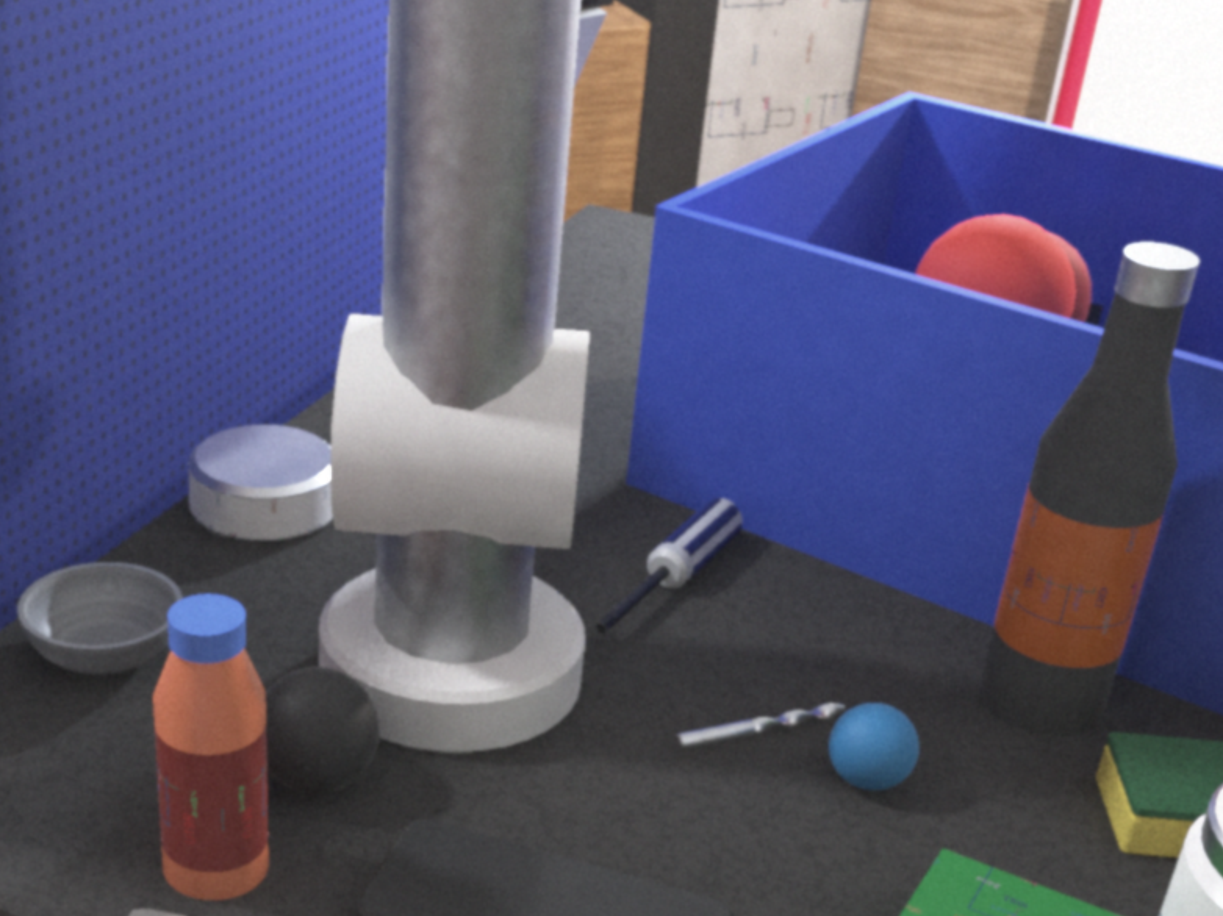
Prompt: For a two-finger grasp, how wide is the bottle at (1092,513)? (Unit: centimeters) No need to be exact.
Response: 6 cm.

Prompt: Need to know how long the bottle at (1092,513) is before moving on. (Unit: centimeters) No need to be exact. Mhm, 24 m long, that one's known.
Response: 24 m can't be right. It looks like about 24 cm.

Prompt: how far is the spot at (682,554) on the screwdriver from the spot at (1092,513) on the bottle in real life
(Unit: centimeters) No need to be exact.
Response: 22 cm.

